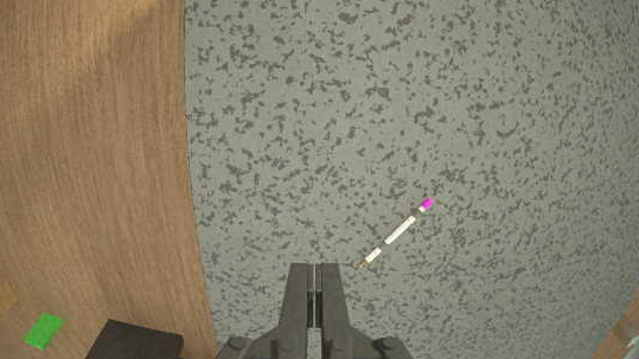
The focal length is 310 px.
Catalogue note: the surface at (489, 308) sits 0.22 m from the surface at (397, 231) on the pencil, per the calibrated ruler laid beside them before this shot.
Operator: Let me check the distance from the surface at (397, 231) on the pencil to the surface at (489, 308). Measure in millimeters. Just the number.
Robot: 220
